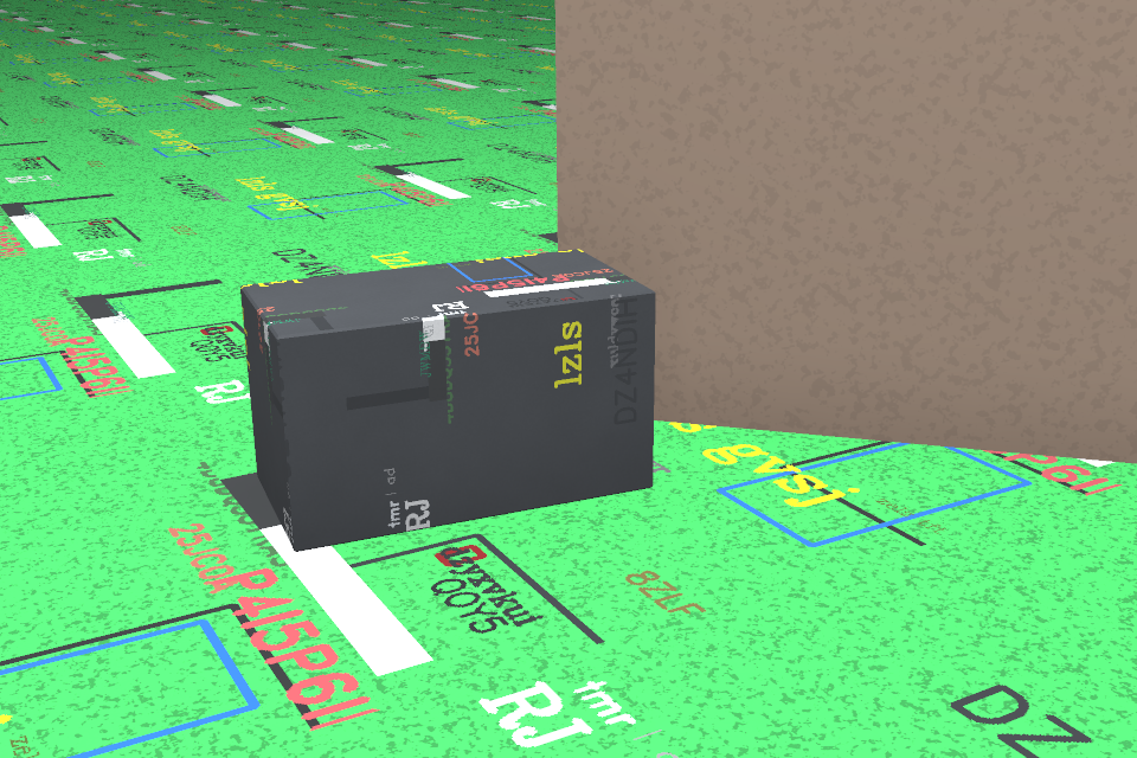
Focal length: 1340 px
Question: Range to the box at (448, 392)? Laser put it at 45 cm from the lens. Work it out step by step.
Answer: Distance = 45.0 cm, as given
There's nothing to calculate: the depth is 45.0 cm.
